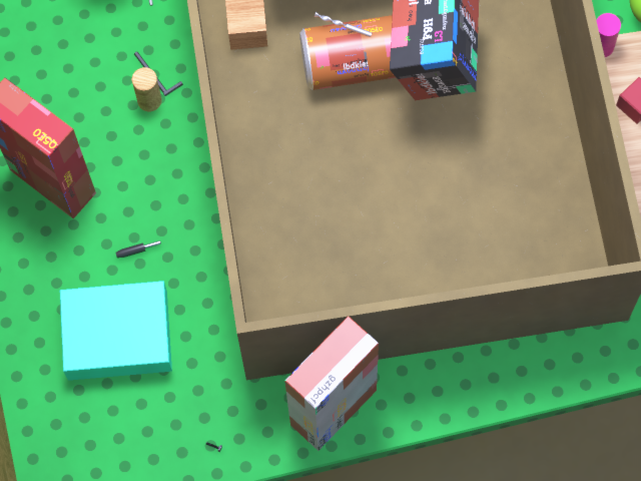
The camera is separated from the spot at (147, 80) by 2.05 m.
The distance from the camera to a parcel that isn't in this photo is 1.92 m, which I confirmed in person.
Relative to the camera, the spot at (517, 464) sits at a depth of 2.86 m.
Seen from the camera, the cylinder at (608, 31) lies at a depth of 2.06 m.
